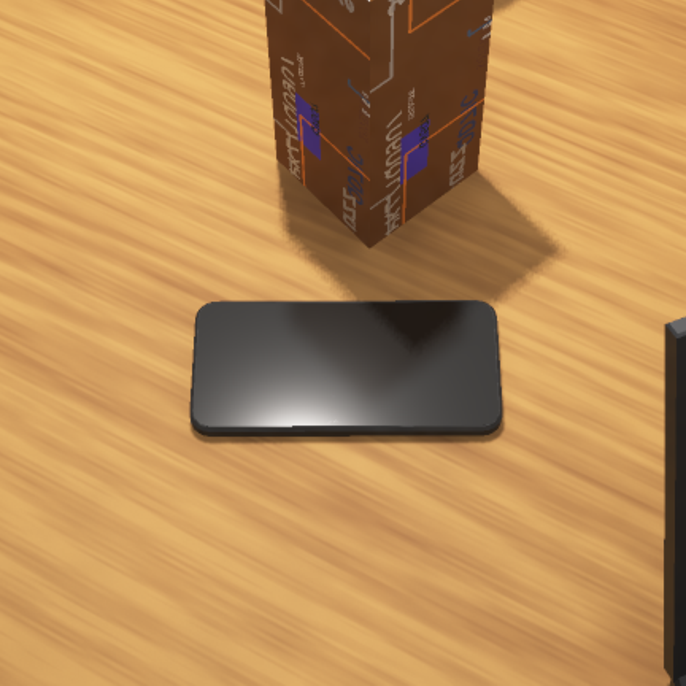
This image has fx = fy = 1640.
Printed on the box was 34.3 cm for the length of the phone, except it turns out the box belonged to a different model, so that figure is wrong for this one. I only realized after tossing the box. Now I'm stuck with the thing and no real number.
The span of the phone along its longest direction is 14.4 cm.
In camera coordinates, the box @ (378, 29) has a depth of 68.2 cm.
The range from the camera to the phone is 76.8 cm.
